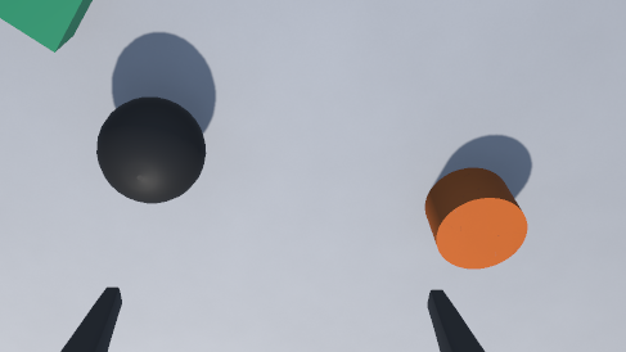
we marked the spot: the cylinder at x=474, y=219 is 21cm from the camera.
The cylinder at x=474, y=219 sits 21cm from the camera.
